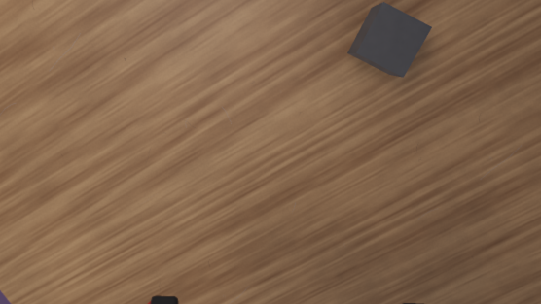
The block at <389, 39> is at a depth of 0.19 metres.
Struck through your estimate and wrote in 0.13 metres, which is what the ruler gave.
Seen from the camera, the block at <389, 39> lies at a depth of 0.13 metres.
